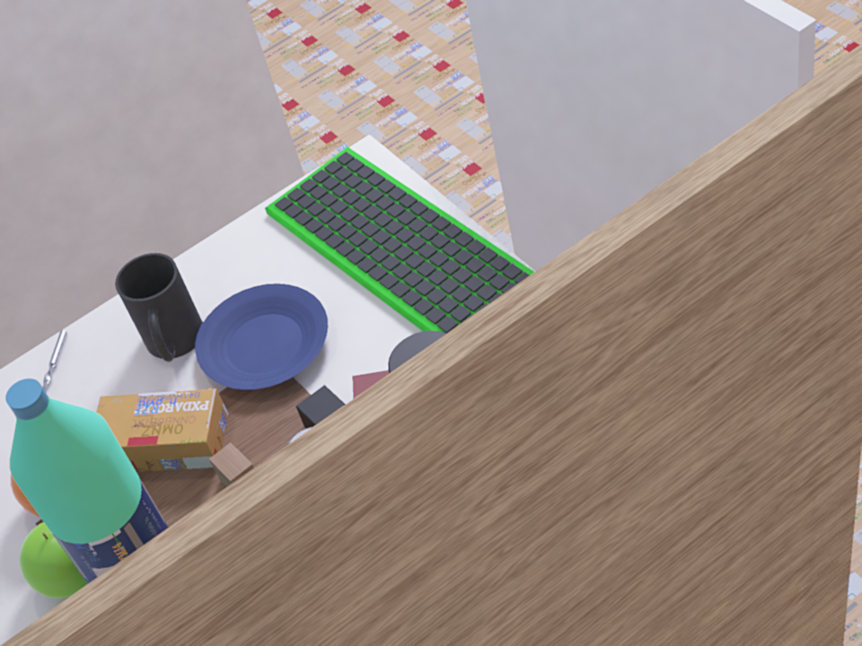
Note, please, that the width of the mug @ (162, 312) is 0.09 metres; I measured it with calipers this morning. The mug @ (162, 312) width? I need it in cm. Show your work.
Real span = 9.0 cm (as stated)
No estimate is needed, so the answer is 9.0 cm.
